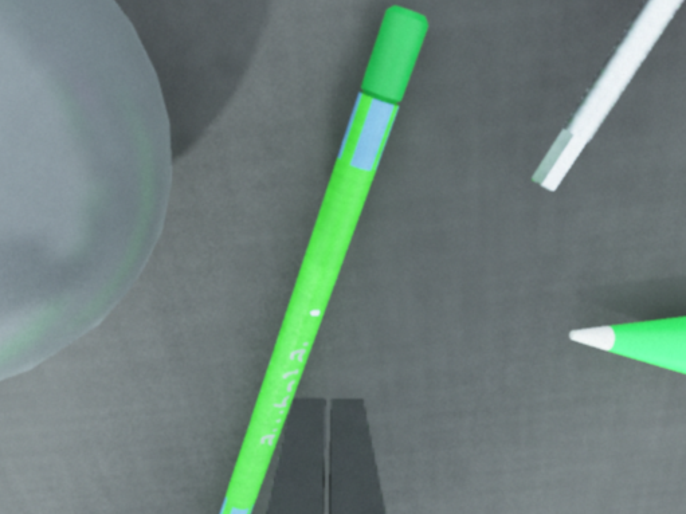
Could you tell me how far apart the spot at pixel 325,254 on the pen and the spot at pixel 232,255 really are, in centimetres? About 2.2 cm.
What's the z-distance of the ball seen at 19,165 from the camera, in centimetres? About 5.1 cm.
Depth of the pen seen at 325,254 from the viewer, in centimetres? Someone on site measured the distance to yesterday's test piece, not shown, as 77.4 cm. About 10.7 cm.
